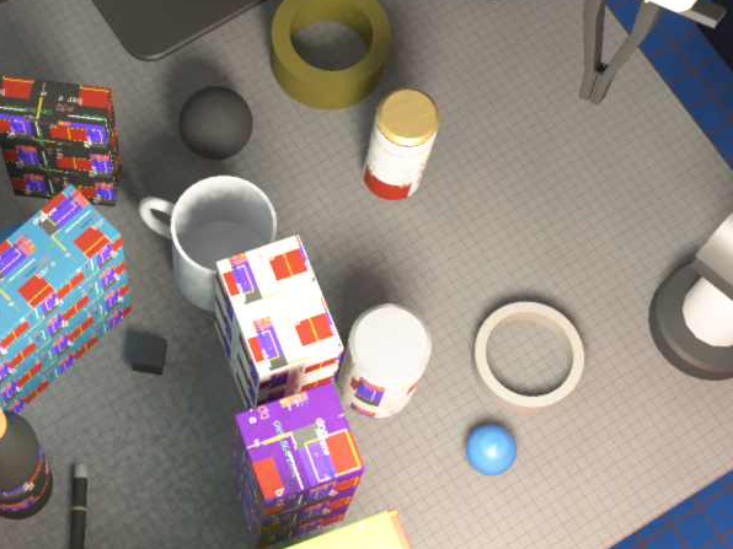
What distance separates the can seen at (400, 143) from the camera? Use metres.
Around 1.34 m.

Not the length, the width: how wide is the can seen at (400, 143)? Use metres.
Around 0.05 m.

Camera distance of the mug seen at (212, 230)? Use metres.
Around 1.44 m.

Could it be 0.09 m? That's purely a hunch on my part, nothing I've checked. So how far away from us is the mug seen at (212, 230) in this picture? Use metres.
Around 1.44 m.

